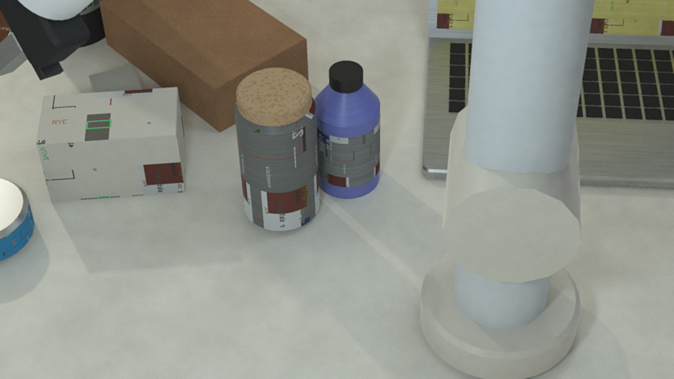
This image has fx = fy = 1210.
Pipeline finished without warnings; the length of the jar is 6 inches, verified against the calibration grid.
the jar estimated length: 6 inches
